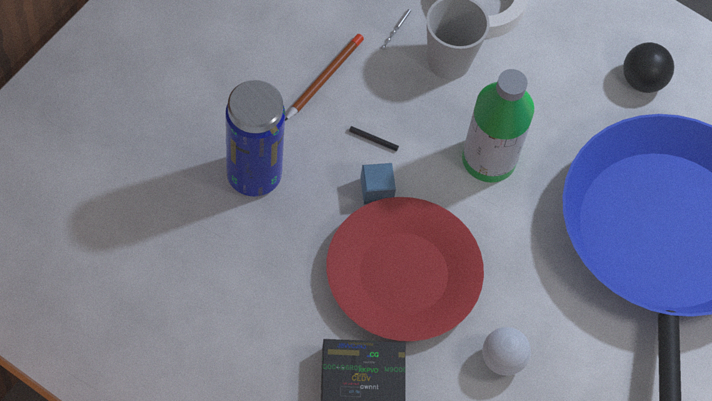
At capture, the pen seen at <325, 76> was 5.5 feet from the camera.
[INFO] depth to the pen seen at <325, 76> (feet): 5.5
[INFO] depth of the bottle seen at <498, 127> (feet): 5.1
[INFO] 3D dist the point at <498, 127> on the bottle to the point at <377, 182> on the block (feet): 0.5
